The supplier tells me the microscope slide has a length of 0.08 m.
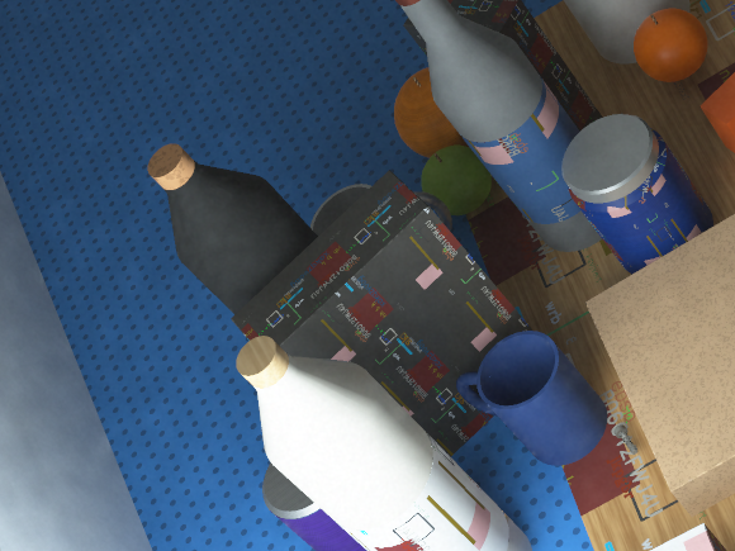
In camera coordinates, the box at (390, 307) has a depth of 1.47 m.
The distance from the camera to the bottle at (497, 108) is 1.51 m.
